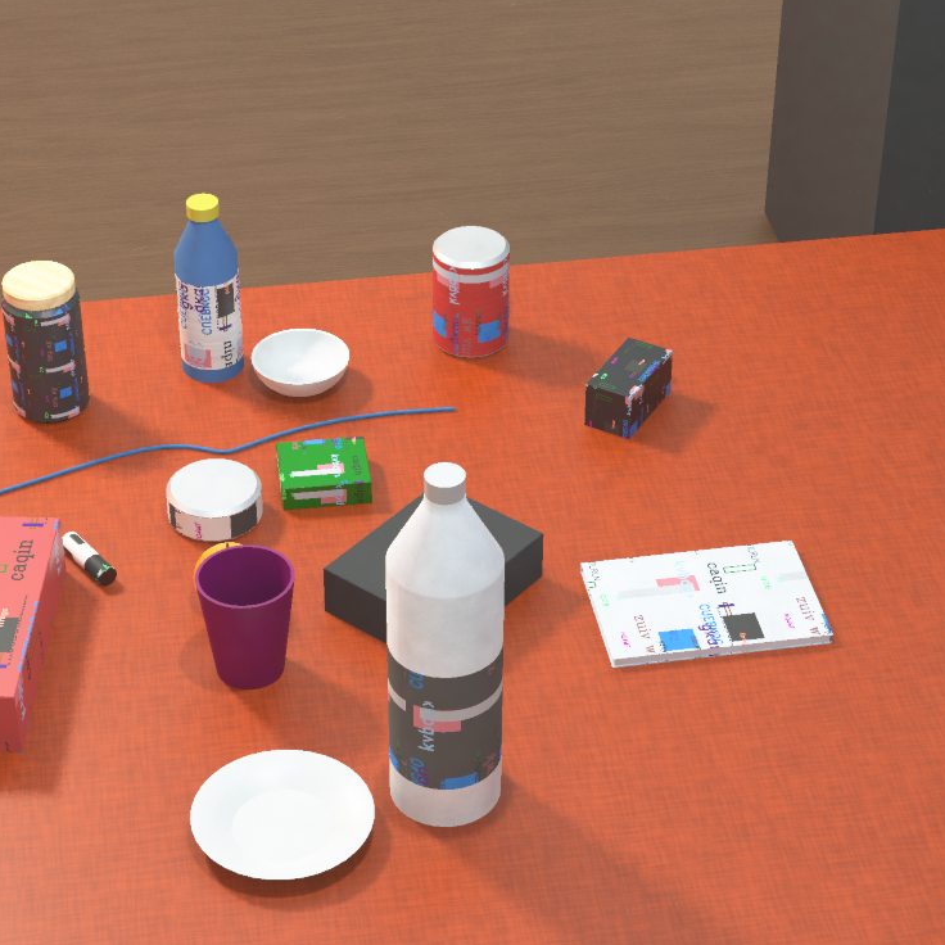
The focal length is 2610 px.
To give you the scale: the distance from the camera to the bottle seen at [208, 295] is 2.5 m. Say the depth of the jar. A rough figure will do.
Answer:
2.4 m.
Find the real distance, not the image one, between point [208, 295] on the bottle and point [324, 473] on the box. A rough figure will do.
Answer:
0.2 m.
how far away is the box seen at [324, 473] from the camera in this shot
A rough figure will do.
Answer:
2.4 m.
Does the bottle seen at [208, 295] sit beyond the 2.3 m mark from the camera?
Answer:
Yes.
